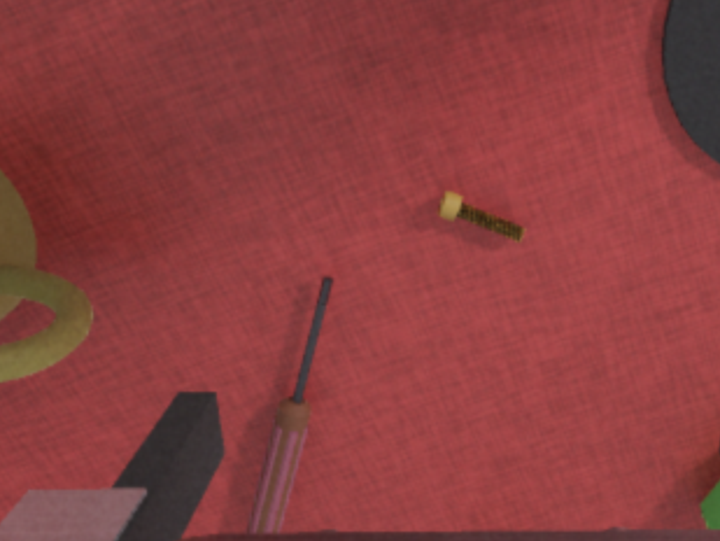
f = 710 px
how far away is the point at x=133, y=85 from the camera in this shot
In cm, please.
24.7 cm.

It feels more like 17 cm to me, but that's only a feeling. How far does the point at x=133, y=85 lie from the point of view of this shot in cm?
24.7 cm.

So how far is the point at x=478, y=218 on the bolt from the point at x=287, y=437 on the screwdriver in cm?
11.1 cm.

